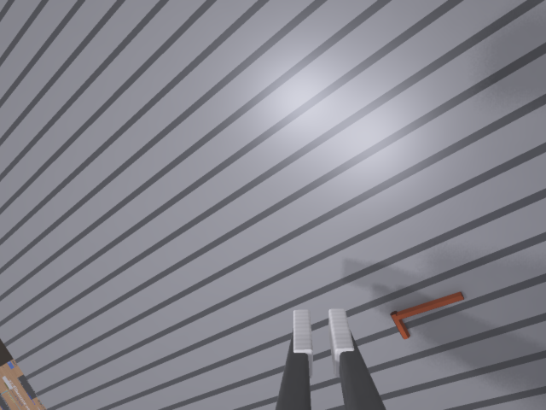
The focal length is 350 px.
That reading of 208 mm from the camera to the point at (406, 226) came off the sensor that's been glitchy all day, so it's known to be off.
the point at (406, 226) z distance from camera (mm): 180
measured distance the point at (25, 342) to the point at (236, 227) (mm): 270
